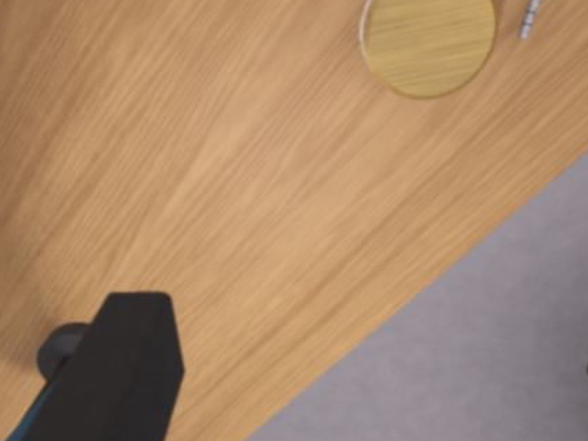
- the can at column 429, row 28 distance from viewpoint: 28.1 centimetres
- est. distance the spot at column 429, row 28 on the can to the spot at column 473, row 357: 127 centimetres
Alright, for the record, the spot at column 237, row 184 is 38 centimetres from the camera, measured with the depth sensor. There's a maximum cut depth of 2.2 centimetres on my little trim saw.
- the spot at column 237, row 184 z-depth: 38 centimetres
